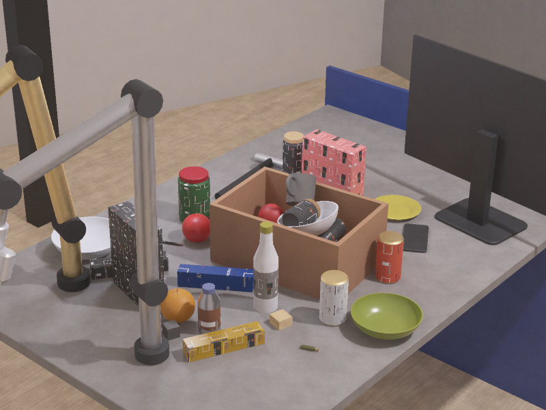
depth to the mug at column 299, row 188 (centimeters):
283
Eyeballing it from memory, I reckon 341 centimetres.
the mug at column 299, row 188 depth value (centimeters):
283
